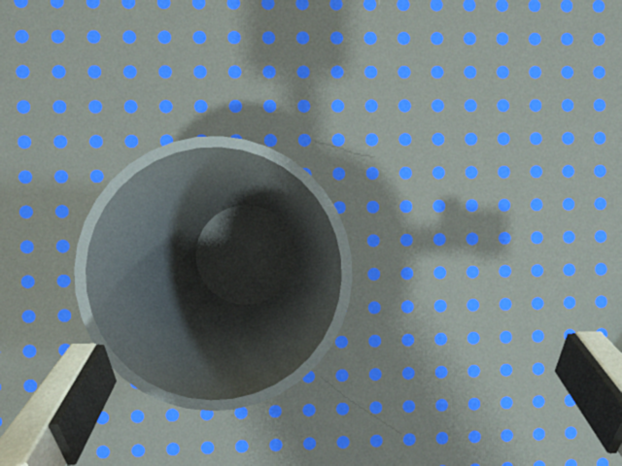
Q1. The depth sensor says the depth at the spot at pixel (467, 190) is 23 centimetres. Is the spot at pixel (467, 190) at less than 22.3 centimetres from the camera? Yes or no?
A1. No.

